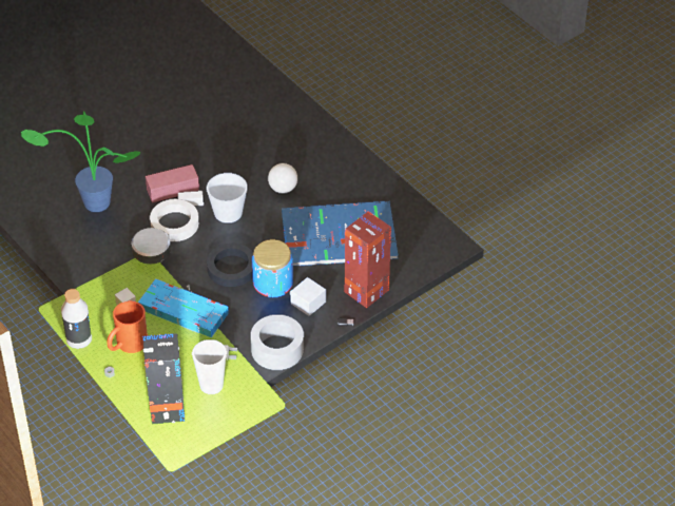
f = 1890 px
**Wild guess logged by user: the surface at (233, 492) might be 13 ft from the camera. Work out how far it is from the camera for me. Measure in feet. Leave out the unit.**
15.2

